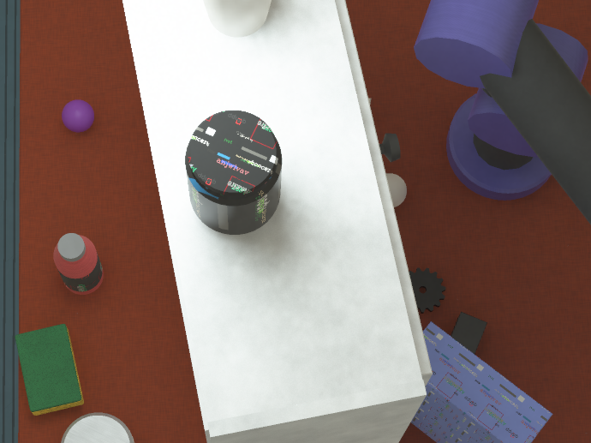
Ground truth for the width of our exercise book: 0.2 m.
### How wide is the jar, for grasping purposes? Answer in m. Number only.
0.08

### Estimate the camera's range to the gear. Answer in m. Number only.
1.83

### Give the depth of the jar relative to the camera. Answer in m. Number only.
1.24

